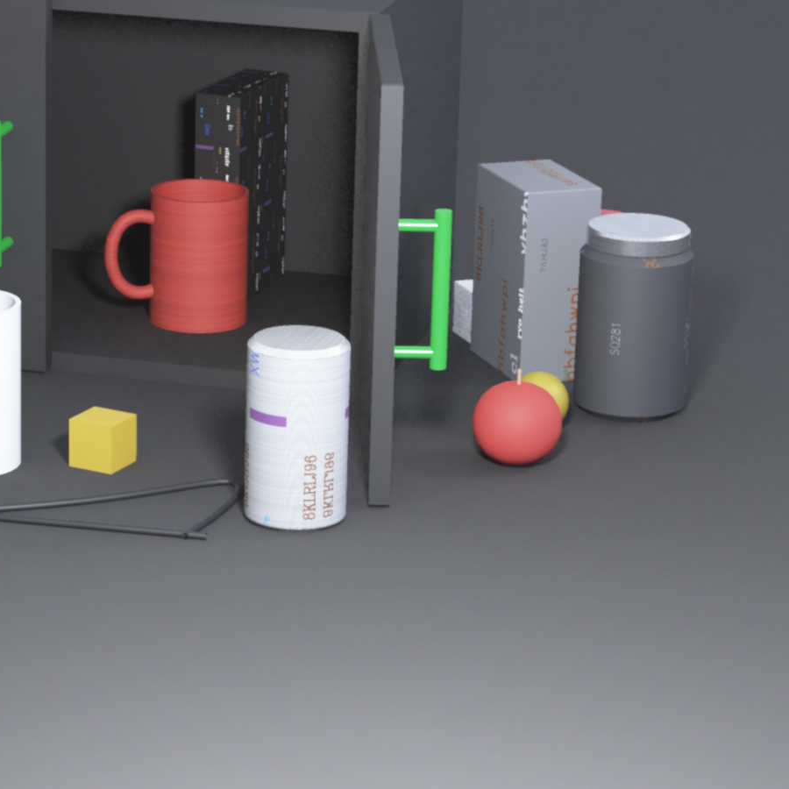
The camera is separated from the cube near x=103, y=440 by 2.27 m.
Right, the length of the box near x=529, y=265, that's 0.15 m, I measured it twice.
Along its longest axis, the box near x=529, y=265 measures 0.15 m.
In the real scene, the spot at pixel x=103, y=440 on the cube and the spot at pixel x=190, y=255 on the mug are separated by 0.28 m, point to point.
